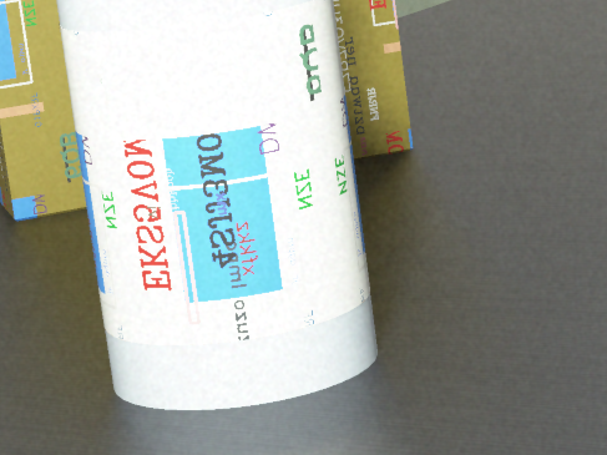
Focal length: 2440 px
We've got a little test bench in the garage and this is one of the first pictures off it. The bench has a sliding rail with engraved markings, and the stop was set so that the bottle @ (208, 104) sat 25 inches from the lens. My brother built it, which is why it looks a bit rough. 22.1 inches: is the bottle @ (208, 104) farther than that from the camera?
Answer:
yes
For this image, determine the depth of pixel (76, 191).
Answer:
about 36.8 inches
